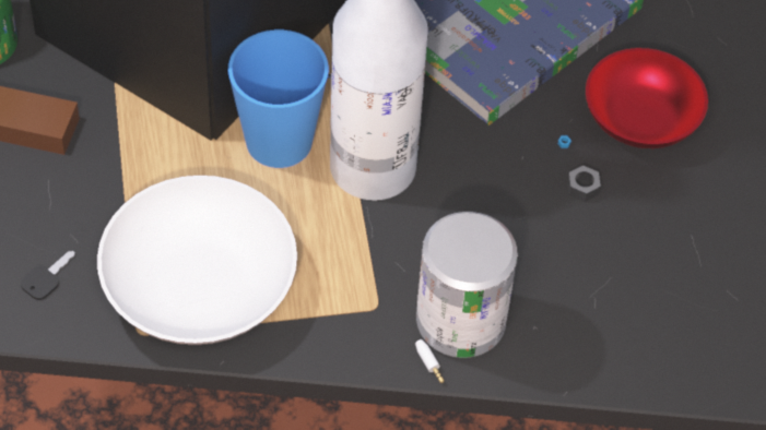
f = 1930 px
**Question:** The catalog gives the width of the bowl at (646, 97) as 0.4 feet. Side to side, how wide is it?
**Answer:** 0.4 feet

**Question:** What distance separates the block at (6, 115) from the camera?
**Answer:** 6.4 feet

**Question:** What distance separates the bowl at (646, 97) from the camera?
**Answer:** 6.6 feet

